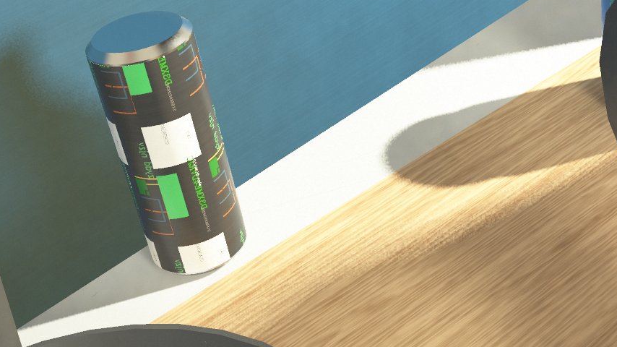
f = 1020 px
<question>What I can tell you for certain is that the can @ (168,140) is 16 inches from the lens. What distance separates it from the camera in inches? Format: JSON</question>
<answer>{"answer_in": 16}</answer>
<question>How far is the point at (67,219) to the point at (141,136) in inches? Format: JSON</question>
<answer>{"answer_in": 12.1}</answer>
